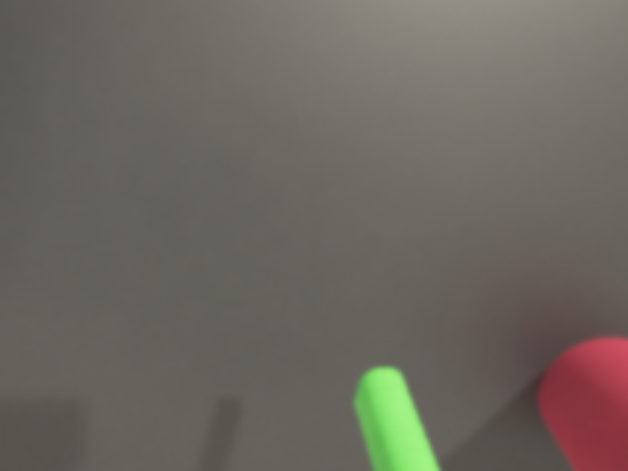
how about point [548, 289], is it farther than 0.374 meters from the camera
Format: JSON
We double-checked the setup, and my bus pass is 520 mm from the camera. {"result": false}
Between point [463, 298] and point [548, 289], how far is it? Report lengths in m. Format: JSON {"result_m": 0.03}
